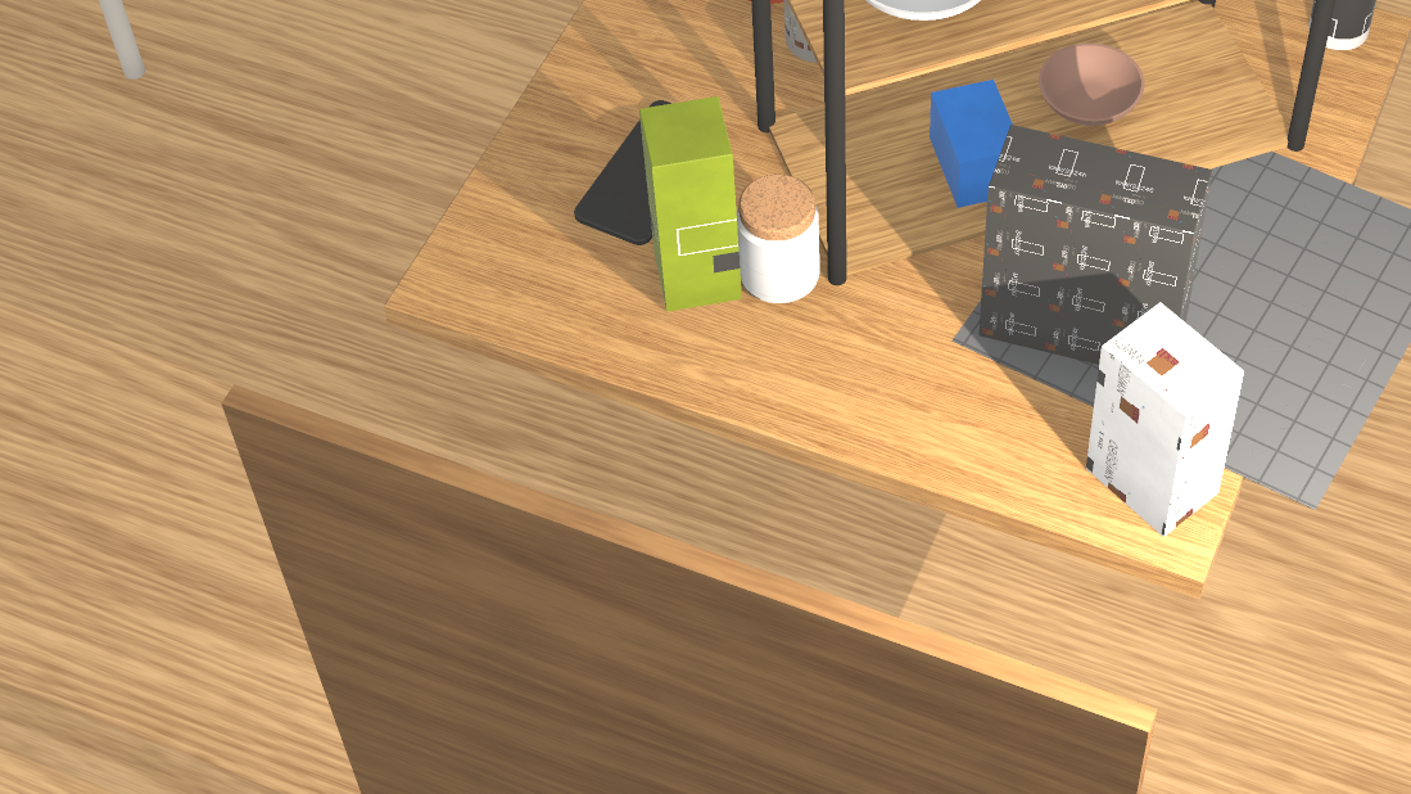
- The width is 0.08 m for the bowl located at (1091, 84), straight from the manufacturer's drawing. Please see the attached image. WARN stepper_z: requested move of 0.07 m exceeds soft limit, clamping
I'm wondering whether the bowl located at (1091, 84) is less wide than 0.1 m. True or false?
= true
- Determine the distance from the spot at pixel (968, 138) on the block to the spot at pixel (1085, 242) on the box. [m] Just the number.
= 0.19
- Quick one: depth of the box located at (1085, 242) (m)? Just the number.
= 1.67
